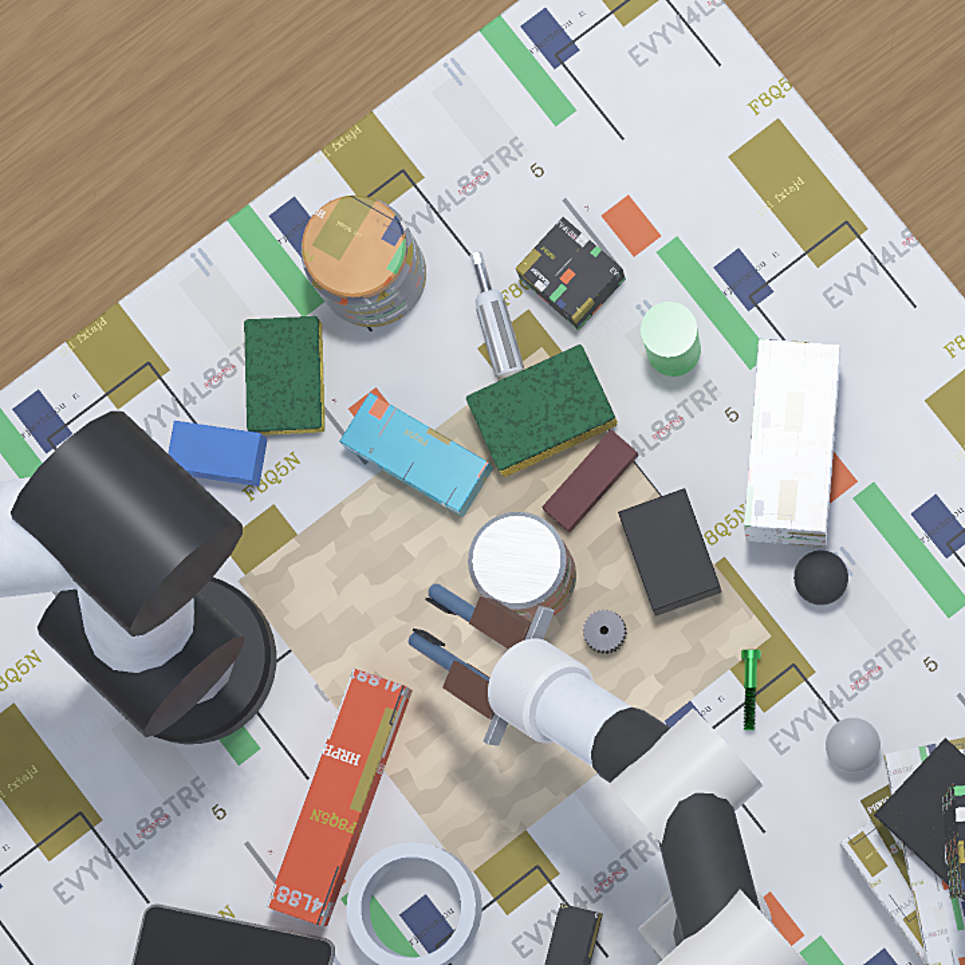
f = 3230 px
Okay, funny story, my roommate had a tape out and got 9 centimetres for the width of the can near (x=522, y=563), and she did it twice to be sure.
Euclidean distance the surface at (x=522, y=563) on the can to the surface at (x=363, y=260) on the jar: 27 centimetres
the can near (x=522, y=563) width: 9 centimetres
